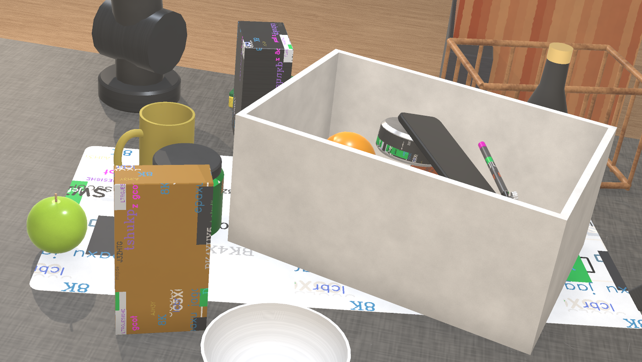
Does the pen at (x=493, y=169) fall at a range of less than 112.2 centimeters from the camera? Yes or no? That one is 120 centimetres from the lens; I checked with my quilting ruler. no
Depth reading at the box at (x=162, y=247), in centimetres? 101.2 centimeters
